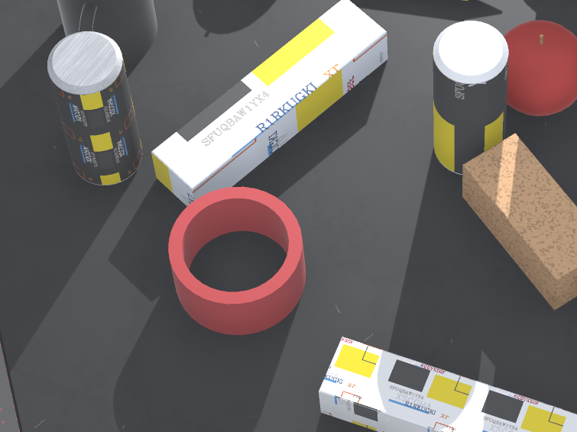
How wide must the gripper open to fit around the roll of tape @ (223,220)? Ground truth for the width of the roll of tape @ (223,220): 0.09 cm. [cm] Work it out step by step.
0.09 cm can't be right, so I'll go by the picture.
Depth: about 164.8 cm
Edges: (172, 271), (302, 250)
Span in the image = sqrt((302 - 172)^2 + (271 - 250)^2) = 132 px
Focal length: about 2340 px
Physical span = depth * span in the image / focal length = 164.8 * 132 / 2340 = 9.3 cm
